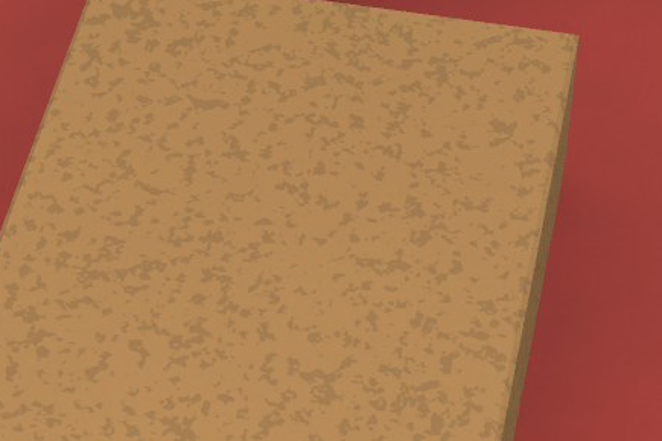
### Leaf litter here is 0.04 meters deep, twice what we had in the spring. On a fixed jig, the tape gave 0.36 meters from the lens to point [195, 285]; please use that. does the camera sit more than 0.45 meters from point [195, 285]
no

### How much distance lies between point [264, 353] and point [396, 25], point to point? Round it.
0.07 meters

